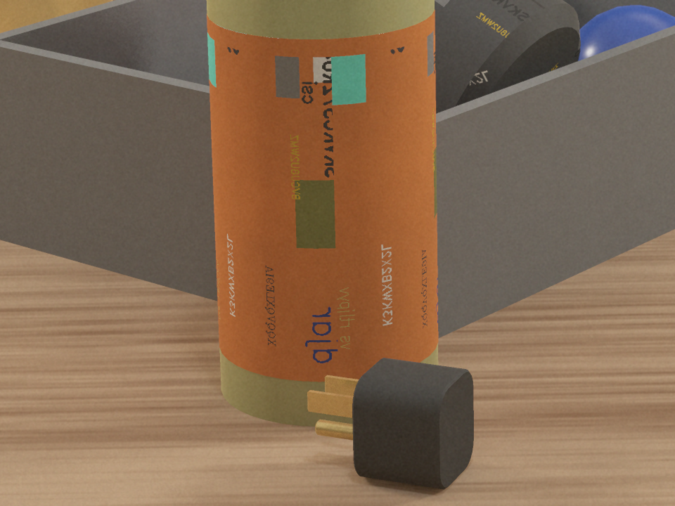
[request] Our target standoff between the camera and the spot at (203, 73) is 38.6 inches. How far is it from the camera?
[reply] I'd estimate 44.2 inches.
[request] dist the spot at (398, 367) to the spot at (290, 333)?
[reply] Estimated: 1.9 inches.
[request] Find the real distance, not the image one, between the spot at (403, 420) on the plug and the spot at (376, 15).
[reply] Looks like 4.7 inches.
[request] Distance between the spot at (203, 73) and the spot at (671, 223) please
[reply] 7.9 inches
